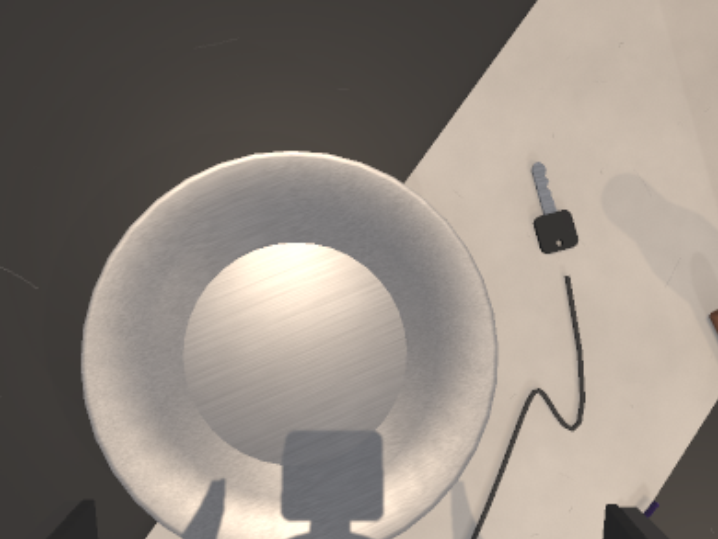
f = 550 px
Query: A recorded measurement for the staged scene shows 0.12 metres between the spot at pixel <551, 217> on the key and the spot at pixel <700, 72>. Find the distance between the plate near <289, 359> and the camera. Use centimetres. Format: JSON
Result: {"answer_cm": 26.8}
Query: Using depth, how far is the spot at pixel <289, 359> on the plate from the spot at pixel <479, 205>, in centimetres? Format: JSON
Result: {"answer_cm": 12.6}
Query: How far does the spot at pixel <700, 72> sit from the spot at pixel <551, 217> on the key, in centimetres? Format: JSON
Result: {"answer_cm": 12}
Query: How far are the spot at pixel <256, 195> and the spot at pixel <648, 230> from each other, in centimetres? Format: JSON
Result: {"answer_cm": 20.7}
